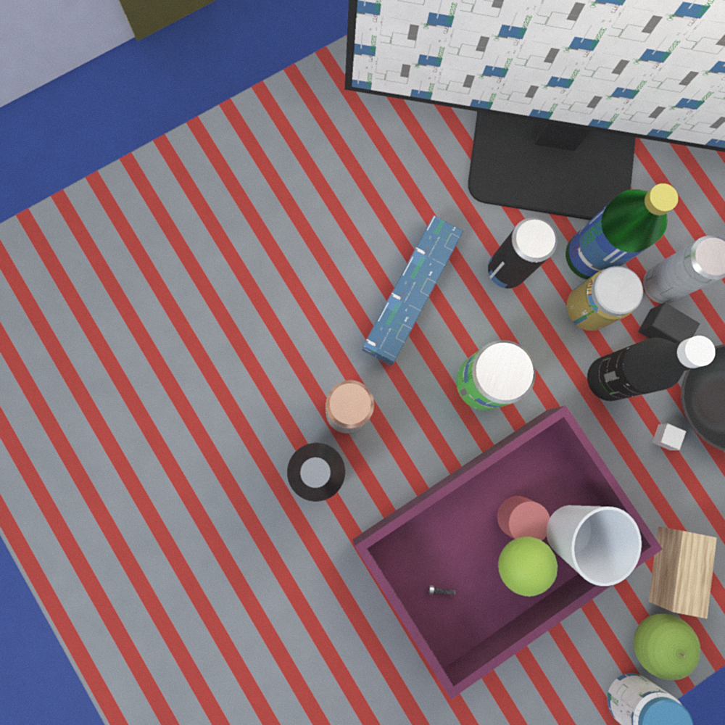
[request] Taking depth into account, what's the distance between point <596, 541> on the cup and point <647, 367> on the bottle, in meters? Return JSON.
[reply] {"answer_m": 0.222}
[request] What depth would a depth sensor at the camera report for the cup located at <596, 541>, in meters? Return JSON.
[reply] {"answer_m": 0.852}
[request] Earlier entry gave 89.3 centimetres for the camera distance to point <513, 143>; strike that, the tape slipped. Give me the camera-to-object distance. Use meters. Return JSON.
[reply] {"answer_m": 0.97}
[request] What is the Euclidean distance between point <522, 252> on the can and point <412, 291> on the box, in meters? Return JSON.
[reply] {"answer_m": 0.153}
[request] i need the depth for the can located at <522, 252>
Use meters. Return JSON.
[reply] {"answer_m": 0.819}
